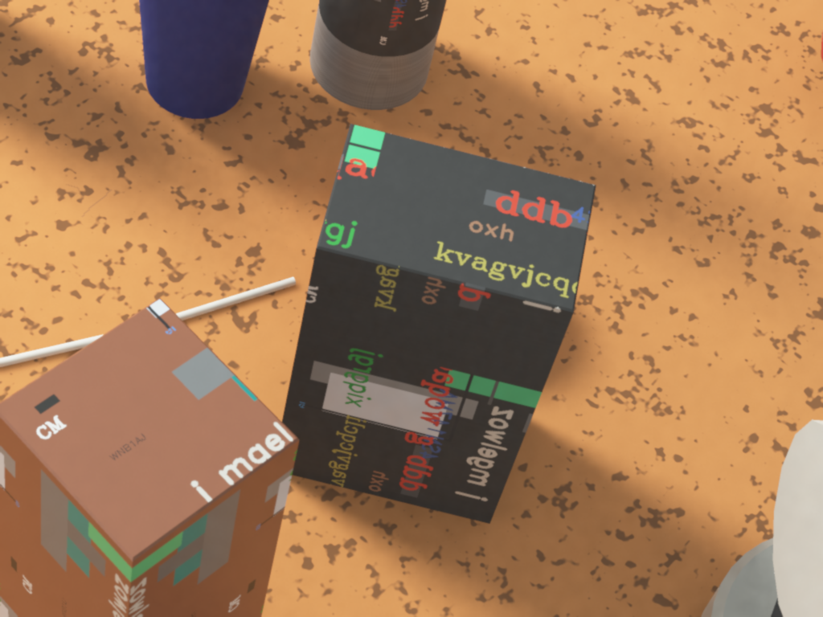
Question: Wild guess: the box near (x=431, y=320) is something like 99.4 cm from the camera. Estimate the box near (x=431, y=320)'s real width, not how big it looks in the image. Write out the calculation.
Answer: Depth: about 75.5 cm
Opposite edges: (307, 295), (555, 357)
Span in the image = sqrt((555 - 307)^2 + (357 - 295)^2) = 256 px
Focal length: about 2000 px
Physical span = depth * span in the image / focal length = 75.5 * 256 / 2000 = 9.7 cm
